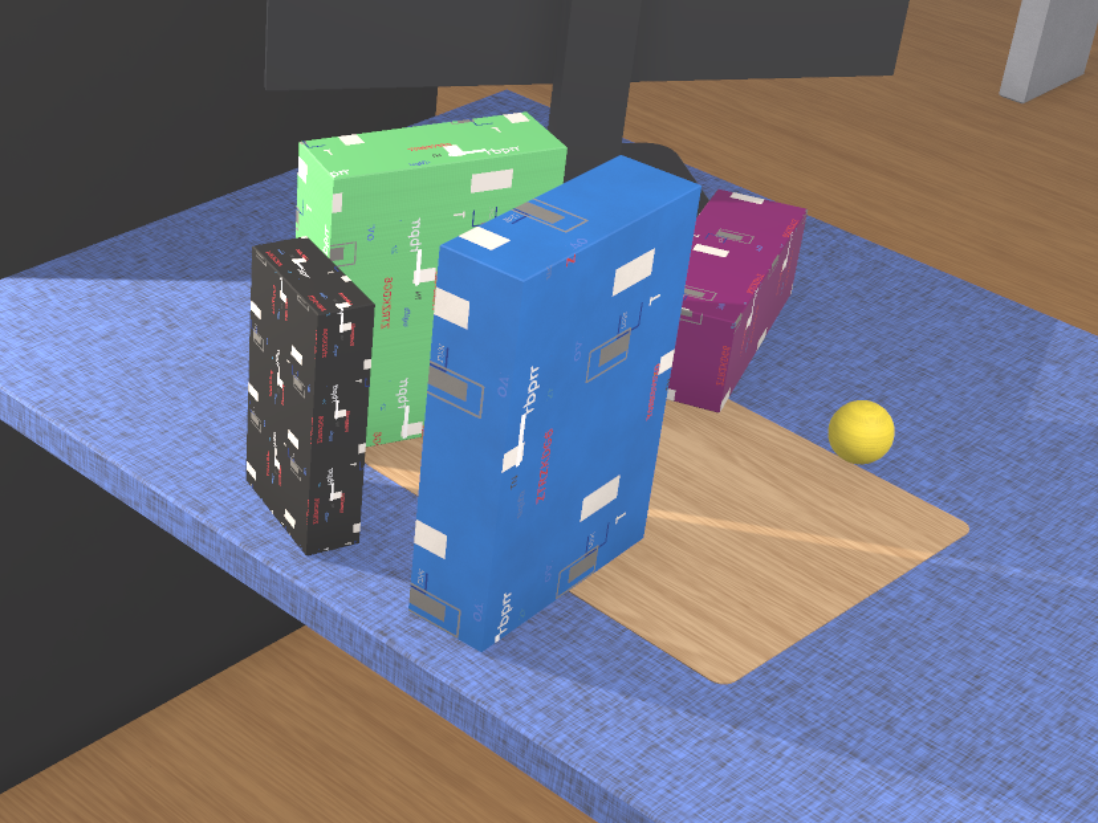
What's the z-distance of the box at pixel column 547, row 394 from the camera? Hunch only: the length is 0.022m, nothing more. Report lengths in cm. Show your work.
Actual size ~ 26.8 cm
Edges: (501, 637), (577, 177)
Size in pixels = sqrt((577 - 501)**2 + (637 - 177)**2) = 466 px
Focal length ~ 2040 px
Depth = focal length * actual size / size in pixels = 2040 * 26.8 / 466 = 117.3 cm
